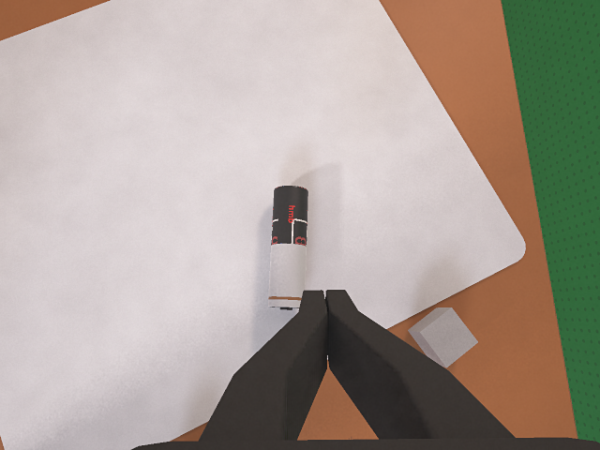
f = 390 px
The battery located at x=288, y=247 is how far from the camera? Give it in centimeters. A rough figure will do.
Looks like 22 cm.

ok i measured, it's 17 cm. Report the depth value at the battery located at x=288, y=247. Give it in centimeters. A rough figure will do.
You said it's 17 cm.

